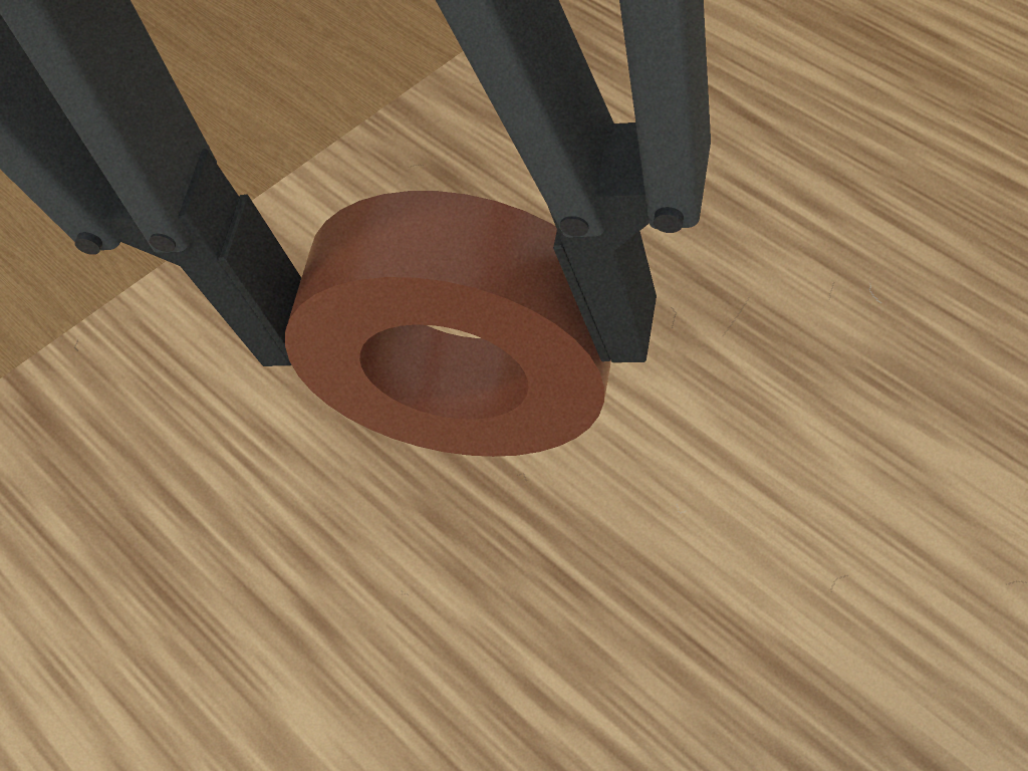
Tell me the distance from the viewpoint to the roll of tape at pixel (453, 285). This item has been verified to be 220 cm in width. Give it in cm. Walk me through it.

220 cm can't be right, so I'll go by the picture.
True size ≈ 5.5 cm
Edge pixels: (299, 288), (598, 354)
Size in the image = √((598 − 299)² + (354 − 288)²) = 306 px
Focal length ≈ 1590 px
Distance = focal length × true size / size in the image = 1590 × 5.5 / 306 = 28.6 cm
